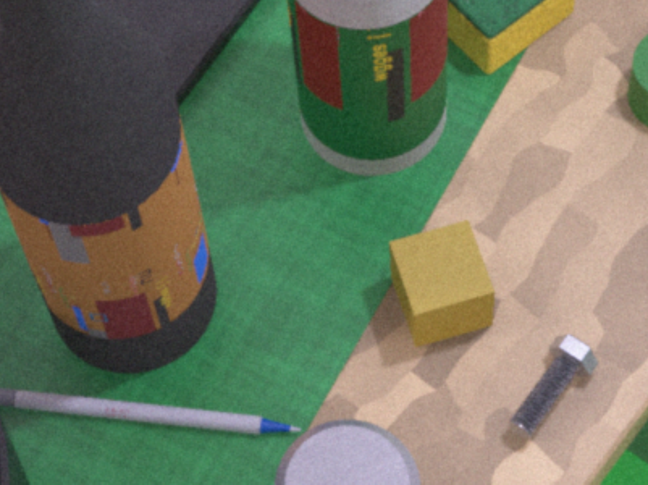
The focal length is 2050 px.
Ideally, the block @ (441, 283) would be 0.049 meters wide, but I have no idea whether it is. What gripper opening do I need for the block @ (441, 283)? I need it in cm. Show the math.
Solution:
Distance from the camera: about 88.5 cm
Edges: (398, 296), (486, 270)
Span in the image = sqrt((486 - 398)^2 + (296 - 270)^2) = 92 px
True span = distance from the camera * span in the image / focal length = 88.5 * 92 / 2050 = 4.0 cm
